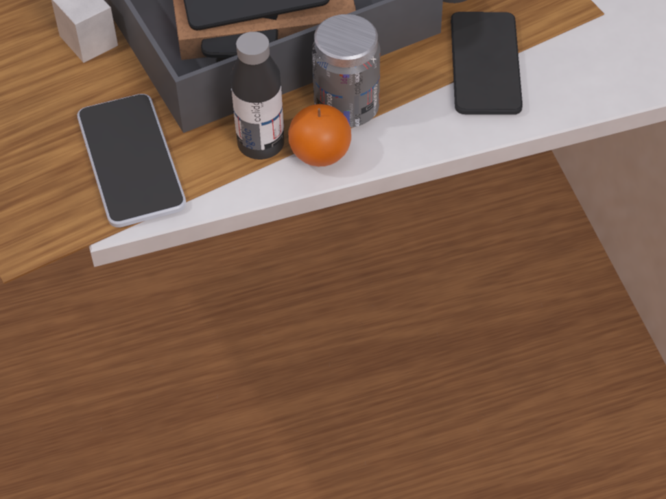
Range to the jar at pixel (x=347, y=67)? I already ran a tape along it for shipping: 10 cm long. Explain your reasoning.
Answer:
Real span = 10.0 cm (your figure)
Edges: (346, 14), (346, 117)
Apparent span = 117 - 14 = 103 px
Focal length ≈ 1430 px
Distance from the camera = focal length * real span / apparent span = 1430 * 10.0 / 103 = 138.8 cm
